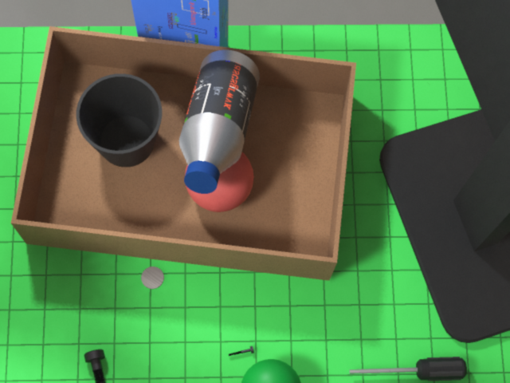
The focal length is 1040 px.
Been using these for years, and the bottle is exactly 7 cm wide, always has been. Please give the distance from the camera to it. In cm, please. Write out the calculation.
Actual span ≈ 7.0 cm (from the question)
Edges: (187, 114), (246, 129)
Span in pixels = sqrt((246 - 187)^2 + (129 - 114)^2) = 61 px
Depth = focal length * actual span / span in pixels = 1040 * 7.0 / 61 = 119.3 cm
